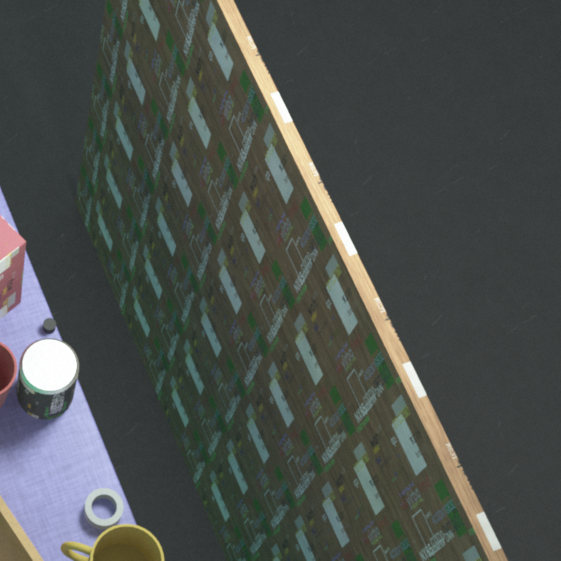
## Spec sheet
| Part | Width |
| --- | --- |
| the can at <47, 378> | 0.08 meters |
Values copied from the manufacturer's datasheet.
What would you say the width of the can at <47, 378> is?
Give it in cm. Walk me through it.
True size: about 8.0 cm, as given
So the width is 8.0 cm.
